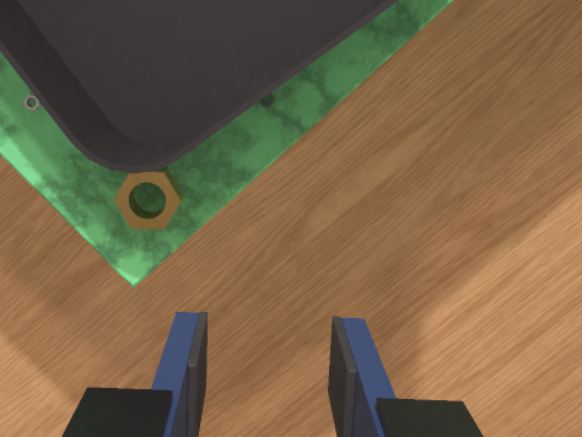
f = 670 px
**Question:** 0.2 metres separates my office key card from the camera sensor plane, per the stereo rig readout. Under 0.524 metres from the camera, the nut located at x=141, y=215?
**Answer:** yes

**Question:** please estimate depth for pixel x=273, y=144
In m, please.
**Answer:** The camera is 0.453 metres from pixel x=273, y=144.

